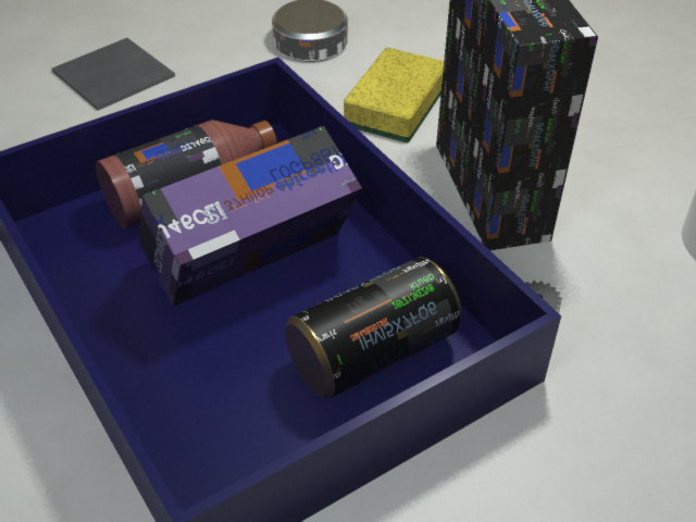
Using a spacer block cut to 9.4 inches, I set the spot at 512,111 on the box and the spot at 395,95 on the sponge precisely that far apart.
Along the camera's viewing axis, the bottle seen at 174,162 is 30.9 inches out.
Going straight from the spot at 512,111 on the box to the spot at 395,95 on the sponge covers 9.4 inches.
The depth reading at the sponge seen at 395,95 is 35.8 inches.
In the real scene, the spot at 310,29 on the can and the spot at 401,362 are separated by 17.7 inches, point to point.
